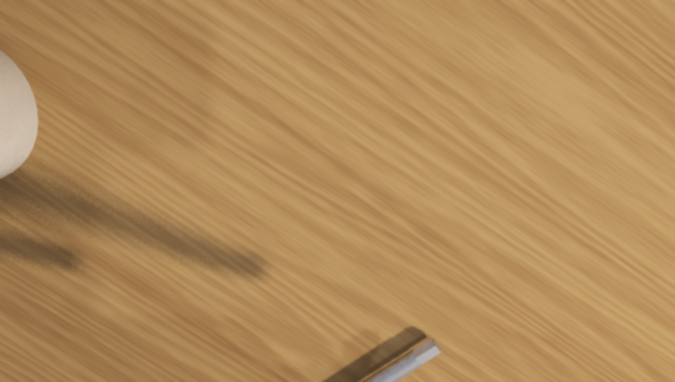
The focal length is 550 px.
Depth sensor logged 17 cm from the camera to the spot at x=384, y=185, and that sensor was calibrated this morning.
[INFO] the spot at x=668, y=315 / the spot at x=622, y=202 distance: 4 cm
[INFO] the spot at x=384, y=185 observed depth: 17 cm
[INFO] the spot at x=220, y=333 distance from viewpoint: 19 cm
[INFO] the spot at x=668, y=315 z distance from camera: 17 cm
